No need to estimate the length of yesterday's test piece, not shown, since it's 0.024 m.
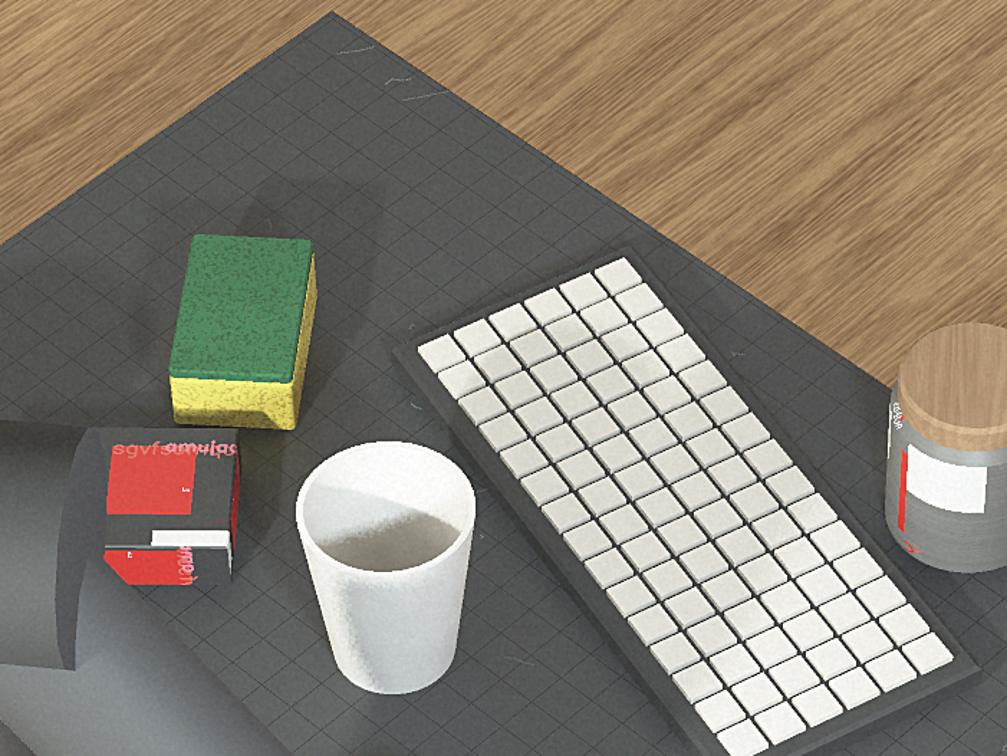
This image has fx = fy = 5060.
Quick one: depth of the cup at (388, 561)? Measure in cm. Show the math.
True span ≈ 10.9 cm
Edge pixels: (368, 444), (432, 681)
Span in the image = √((432 − 368)² + (681 − 444)²) = 245 px
Depth = focal length × true span / span in the image = 5060 × 10.9 / 245 = 225.1 cm
